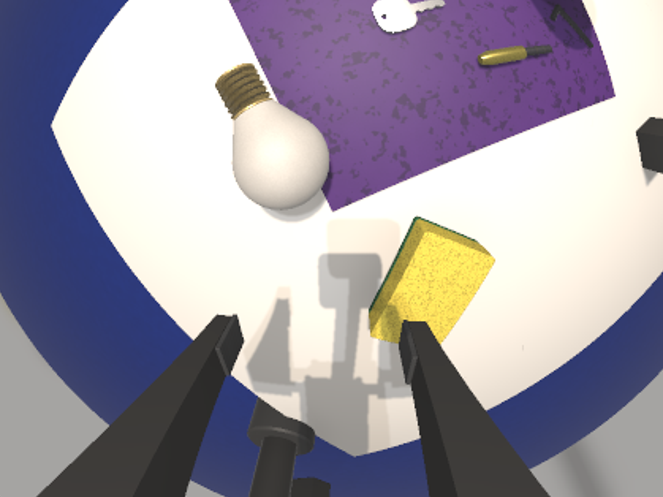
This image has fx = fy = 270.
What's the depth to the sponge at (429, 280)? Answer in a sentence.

The sponge at (429, 280) sits 16.4 cm from the camera.

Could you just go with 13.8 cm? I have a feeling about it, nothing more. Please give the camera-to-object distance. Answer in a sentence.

The z-distance from the camera to the sponge at (429, 280) is 16.4 cm.

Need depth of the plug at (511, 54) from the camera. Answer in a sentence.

Along the camera's viewing axis, the plug at (511, 54) is 11.6 cm out.

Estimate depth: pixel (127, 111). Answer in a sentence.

The z-distance from the camera to pixel (127, 111) is 16 cm.

